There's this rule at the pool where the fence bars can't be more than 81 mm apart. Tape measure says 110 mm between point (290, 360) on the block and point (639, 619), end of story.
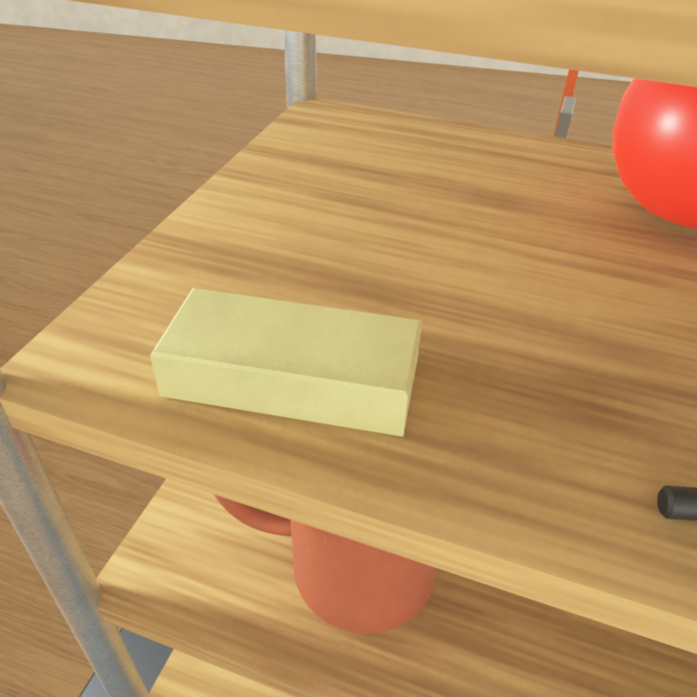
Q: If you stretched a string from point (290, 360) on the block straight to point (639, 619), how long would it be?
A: 110 mm
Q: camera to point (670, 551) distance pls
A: 166 mm
